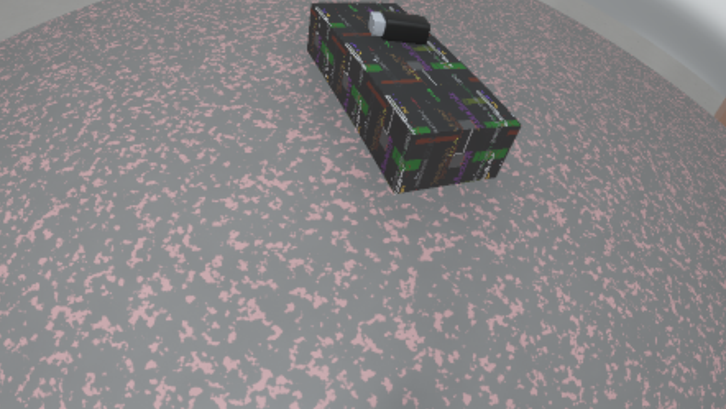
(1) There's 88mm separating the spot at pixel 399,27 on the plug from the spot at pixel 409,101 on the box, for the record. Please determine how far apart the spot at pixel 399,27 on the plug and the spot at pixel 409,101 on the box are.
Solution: 88mm
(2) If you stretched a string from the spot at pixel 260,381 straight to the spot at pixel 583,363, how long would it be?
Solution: 189mm
